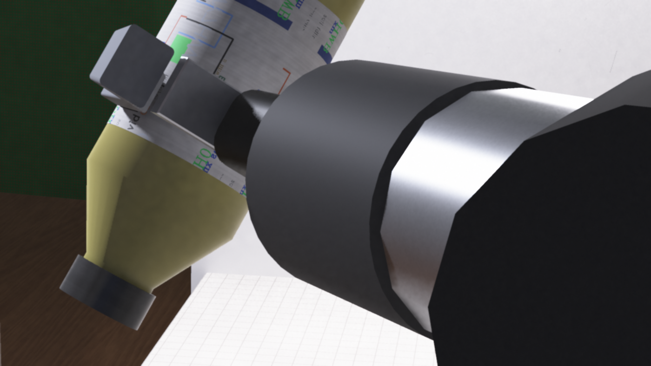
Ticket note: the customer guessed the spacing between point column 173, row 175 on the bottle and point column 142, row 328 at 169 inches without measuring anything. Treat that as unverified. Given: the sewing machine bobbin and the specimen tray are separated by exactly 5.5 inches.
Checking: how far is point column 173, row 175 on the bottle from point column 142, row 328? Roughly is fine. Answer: about 103 inches
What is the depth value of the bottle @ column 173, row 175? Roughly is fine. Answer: about 18 inches
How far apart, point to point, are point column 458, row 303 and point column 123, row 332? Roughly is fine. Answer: about 111 inches
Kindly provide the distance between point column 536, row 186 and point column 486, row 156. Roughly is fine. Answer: about 2 inches
